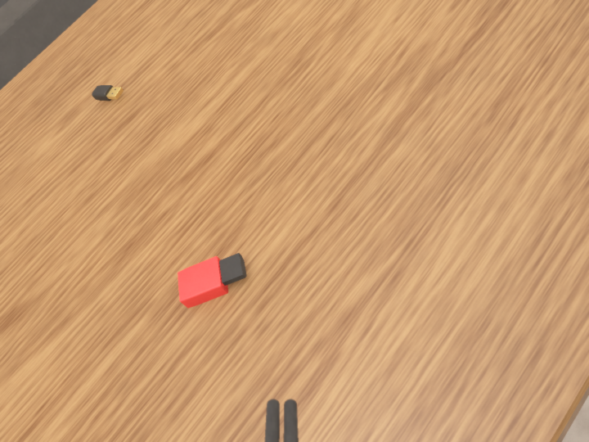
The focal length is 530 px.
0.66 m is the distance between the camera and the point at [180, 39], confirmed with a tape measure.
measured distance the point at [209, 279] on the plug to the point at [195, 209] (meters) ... 0.09
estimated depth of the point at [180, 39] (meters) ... 0.66
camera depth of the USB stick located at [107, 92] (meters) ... 0.63
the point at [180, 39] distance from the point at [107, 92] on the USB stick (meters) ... 0.11
